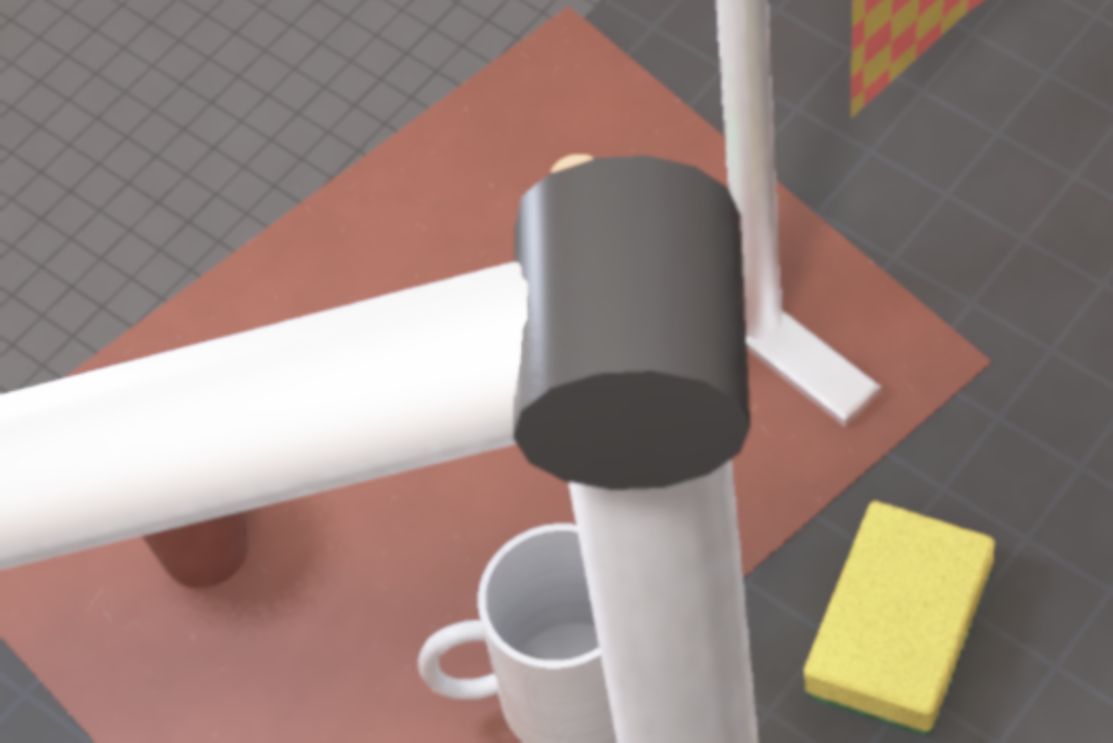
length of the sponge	11cm
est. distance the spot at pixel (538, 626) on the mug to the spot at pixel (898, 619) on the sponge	19cm
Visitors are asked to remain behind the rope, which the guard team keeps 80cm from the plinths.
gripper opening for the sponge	7cm
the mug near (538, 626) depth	160cm
